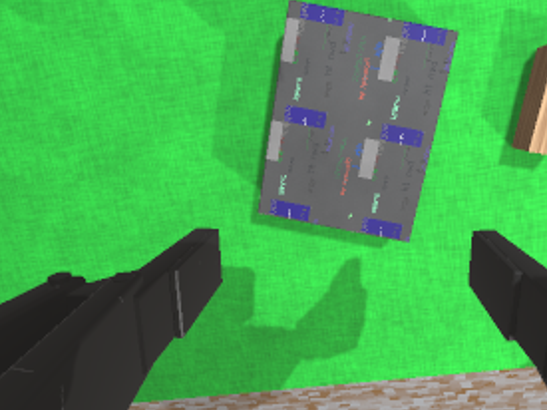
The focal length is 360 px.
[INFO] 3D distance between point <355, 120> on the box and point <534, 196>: 13.9 cm
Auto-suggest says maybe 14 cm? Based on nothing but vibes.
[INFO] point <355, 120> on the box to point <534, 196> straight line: 13.9 cm
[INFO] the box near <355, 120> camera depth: 19.8 cm
